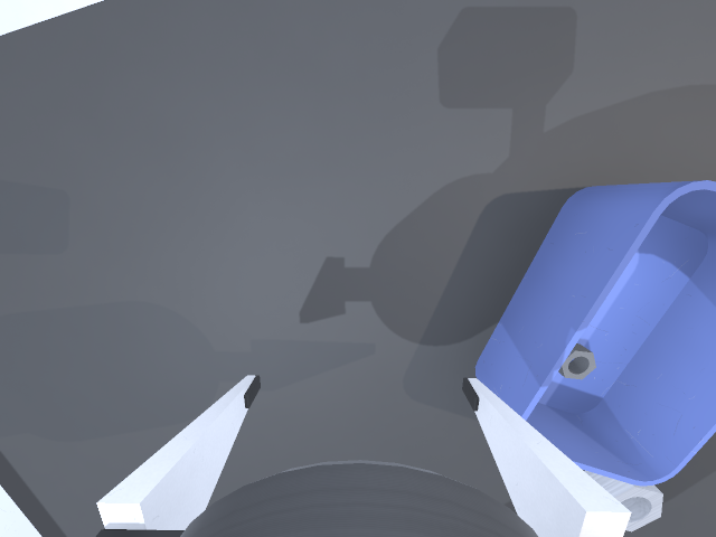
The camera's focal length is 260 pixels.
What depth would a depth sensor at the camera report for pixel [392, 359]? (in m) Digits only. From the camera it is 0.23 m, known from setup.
0.23
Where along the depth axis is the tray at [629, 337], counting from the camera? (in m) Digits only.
0.218
